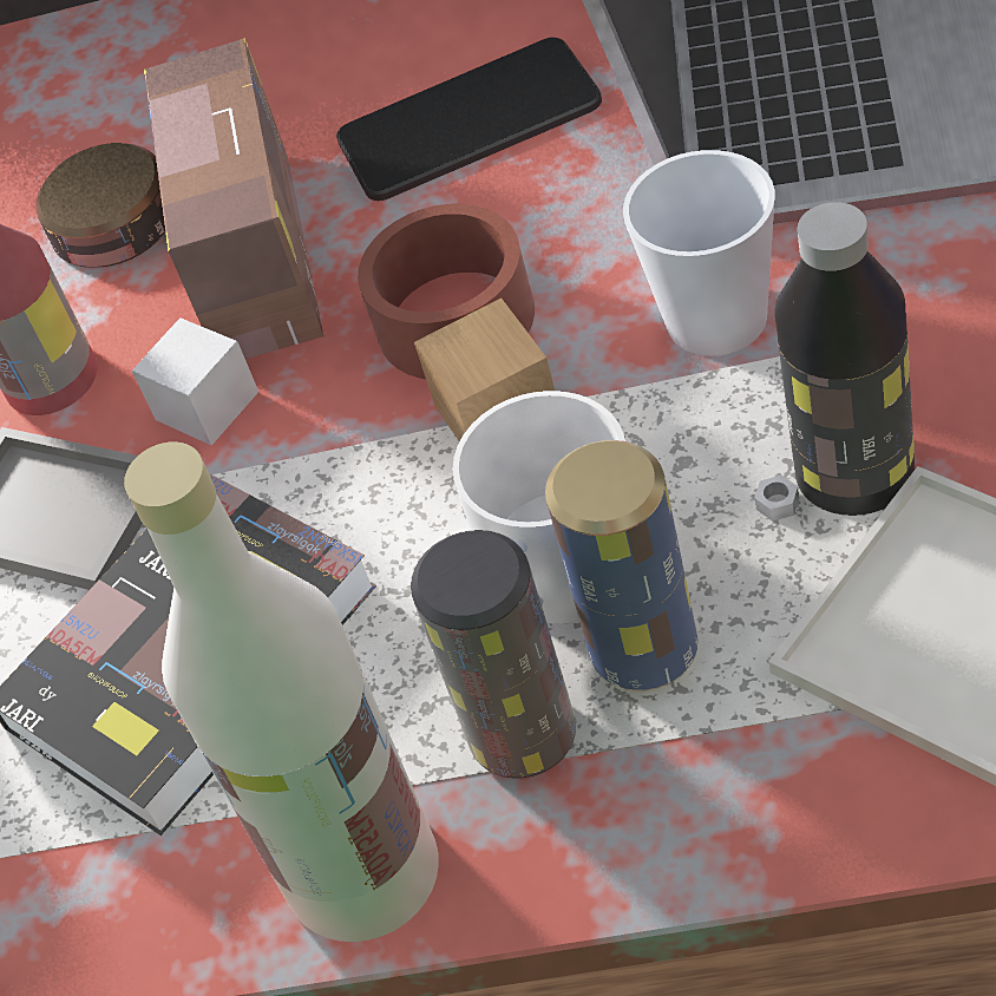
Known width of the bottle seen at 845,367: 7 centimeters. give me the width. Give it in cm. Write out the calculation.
True size = 7.0 cm (your figure)
No estimate is needed, so the answer is 7.0 cm.
